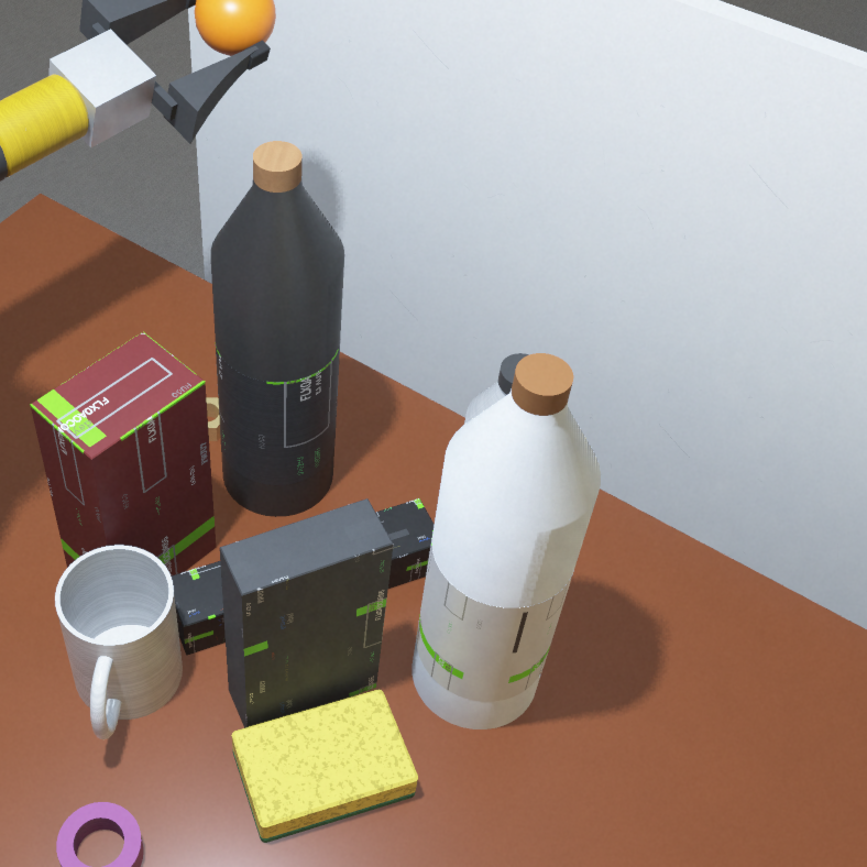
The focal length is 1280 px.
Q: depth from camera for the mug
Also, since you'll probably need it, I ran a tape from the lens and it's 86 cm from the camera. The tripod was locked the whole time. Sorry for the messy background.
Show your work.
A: Distance from the camera ≈ 86.0 cm (from the question)
No estimate is needed, so the answer is 86.0 cm.
